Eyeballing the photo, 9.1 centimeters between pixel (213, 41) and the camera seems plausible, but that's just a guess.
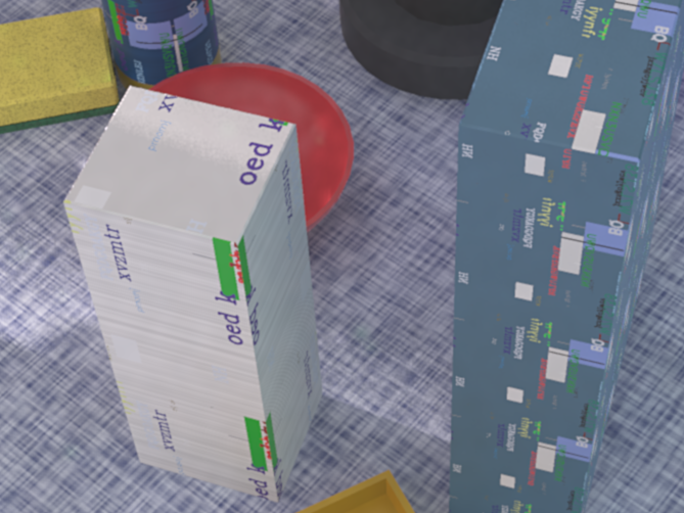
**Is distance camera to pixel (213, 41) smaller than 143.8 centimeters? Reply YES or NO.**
YES.

